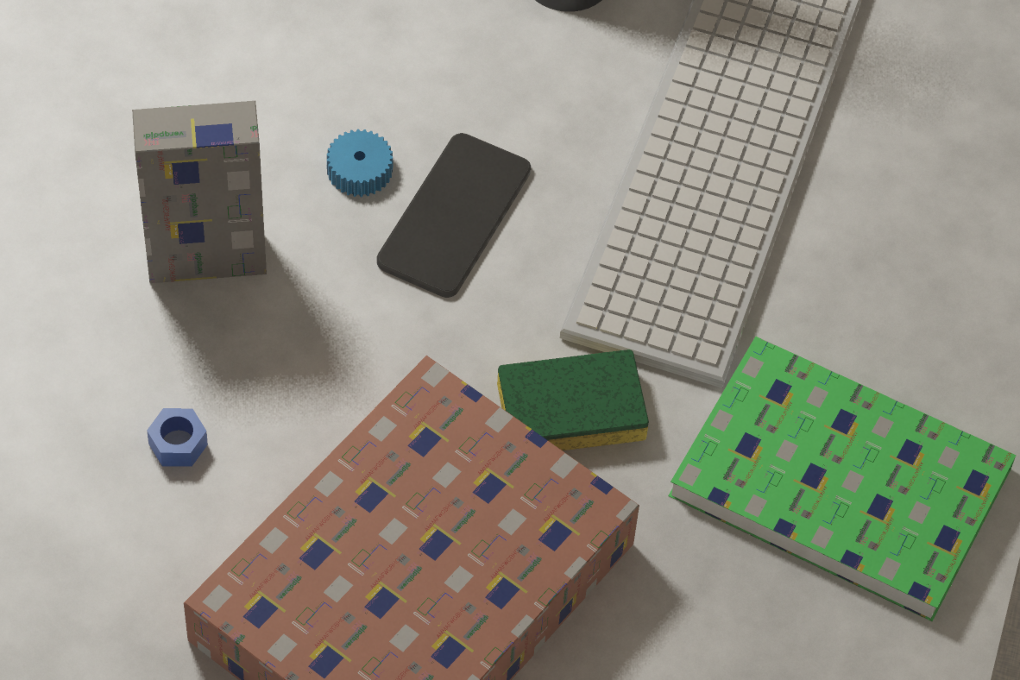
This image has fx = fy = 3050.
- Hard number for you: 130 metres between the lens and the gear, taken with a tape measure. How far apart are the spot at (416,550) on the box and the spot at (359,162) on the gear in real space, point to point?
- About 0.37 metres apart.
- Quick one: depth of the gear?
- Roughly 2.4 metres. The 130 metres figure must have the wrong number or unit.
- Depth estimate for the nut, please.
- 2.28 metres.
